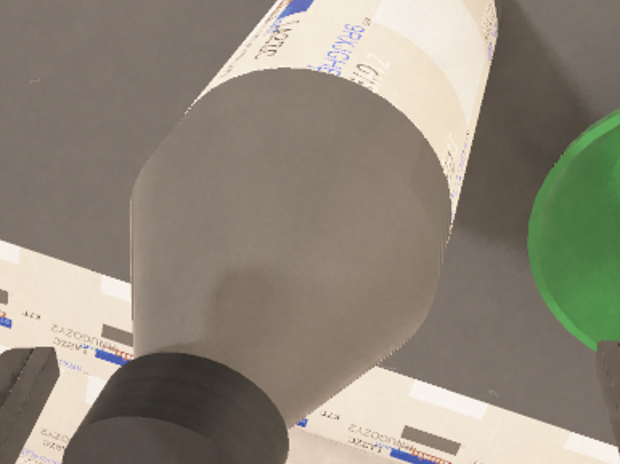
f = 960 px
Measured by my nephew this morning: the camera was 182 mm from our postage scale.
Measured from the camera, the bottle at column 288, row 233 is 159 mm away.
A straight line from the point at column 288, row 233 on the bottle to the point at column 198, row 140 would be 27 mm long.
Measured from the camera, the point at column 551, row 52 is 292 mm away.
